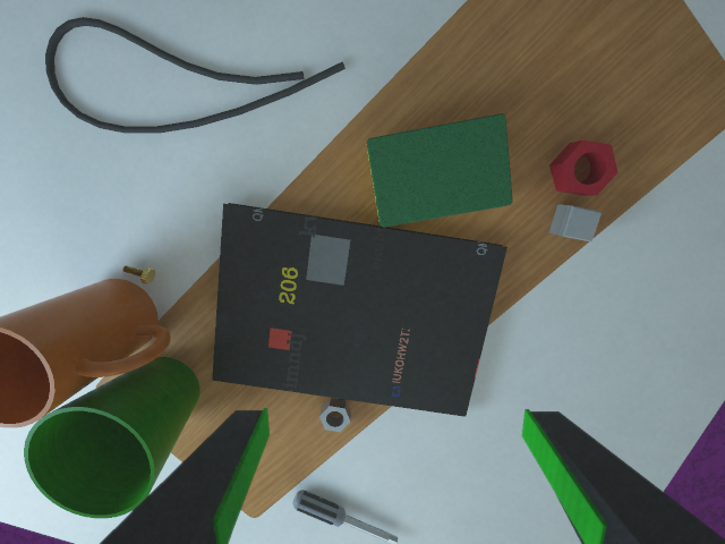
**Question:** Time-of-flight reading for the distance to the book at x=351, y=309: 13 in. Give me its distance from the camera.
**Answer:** 13 in

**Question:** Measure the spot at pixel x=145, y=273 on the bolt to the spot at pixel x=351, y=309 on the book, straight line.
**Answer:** 7.3 in

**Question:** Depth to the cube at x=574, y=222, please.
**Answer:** 11.7 in

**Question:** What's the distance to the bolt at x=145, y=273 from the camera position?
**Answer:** 12.8 in

